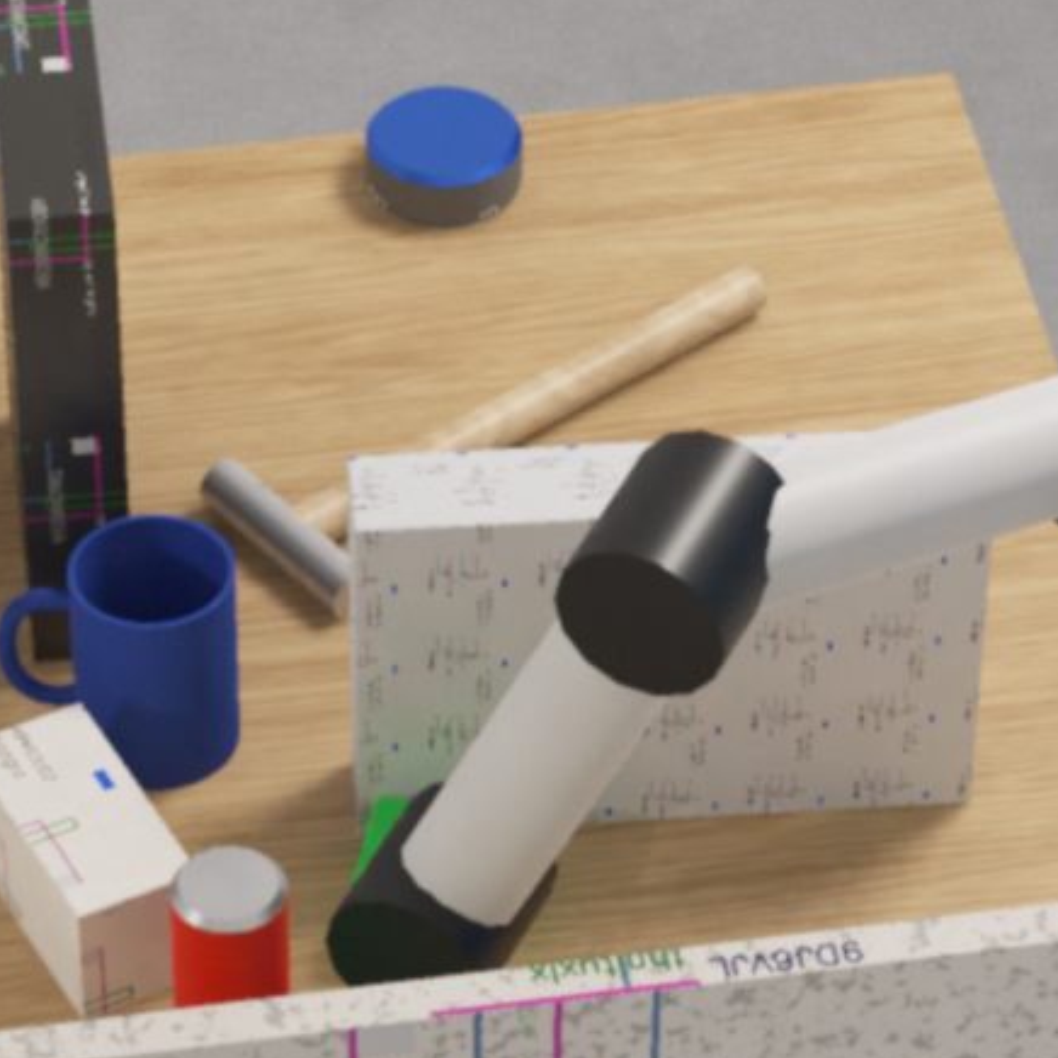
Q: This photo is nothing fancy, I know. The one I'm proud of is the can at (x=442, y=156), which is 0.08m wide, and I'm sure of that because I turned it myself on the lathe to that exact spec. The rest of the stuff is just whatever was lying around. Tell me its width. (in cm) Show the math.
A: Real span = 8.0 cm (your figure)
So the width is 8.0 cm.
